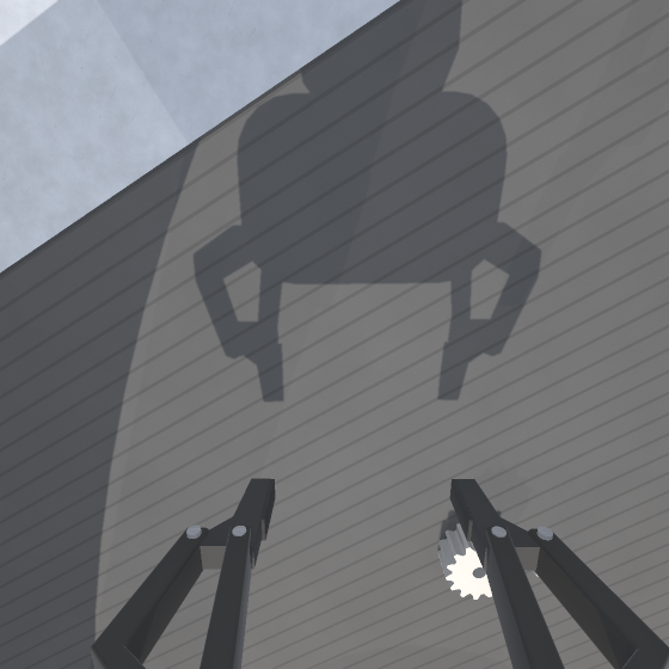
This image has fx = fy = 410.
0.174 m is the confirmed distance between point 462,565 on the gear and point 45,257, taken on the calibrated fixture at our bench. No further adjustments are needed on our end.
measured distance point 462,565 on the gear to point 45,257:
0.174 m
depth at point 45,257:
0.128 m
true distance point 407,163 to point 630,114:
0.064 m
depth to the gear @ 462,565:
0.146 m
